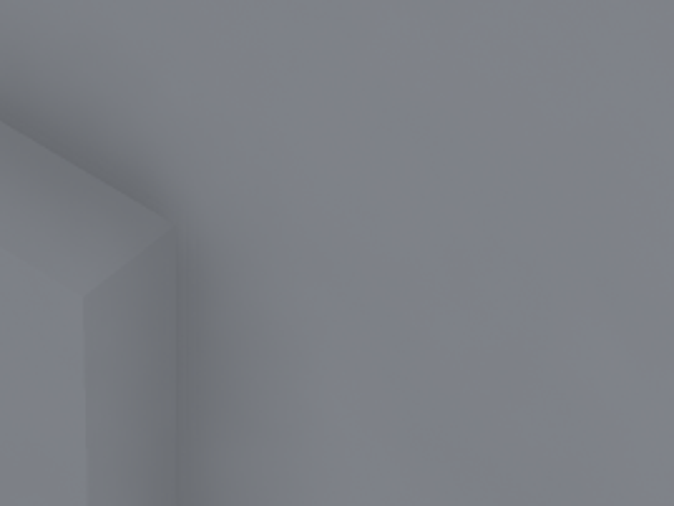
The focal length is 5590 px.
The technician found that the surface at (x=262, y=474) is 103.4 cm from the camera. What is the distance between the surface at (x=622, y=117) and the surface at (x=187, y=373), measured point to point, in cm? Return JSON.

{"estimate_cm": 15.1}

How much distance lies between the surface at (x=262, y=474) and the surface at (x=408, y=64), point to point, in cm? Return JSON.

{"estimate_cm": 12.3}

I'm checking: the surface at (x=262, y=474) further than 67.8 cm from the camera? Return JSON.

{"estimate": true}

